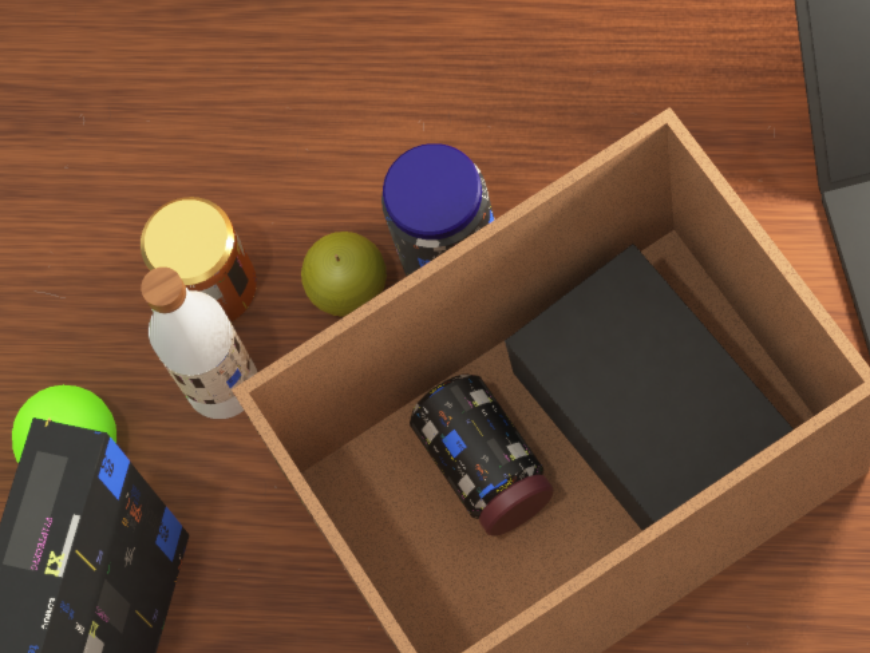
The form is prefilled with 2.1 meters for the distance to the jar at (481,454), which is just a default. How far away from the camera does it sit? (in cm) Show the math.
Actual span ≈ 12.4 cm
Edge pixels: (435, 386), (526, 520)
Span in the image = √((526 - 435)² + (520 - 386)²) = 162 px
Focal length ≈ 2520 px
Distance = focal length × actual span / span in the image = 2520 × 12.4 / 162 = 192.9 cm
